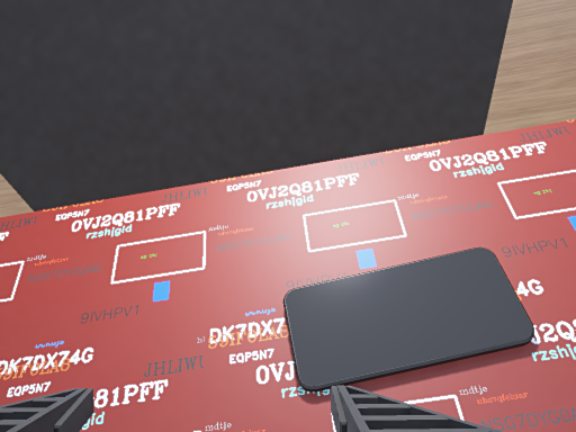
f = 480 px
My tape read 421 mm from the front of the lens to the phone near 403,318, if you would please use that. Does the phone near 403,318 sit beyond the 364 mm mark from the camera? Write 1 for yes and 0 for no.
1
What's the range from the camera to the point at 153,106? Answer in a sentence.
It's 1045 mm away.
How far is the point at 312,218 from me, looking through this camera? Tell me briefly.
519 mm from the camera.
